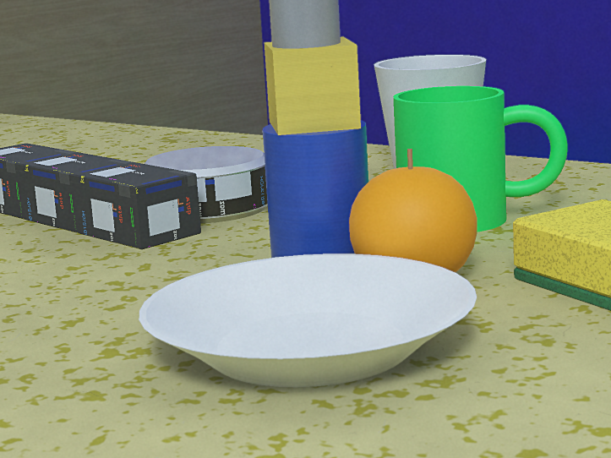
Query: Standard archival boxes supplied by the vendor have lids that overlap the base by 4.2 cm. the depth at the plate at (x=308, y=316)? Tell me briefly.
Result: Around 60.7 cm.
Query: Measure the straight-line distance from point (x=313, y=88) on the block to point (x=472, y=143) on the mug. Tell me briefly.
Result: That's roughly 12.4 cm.
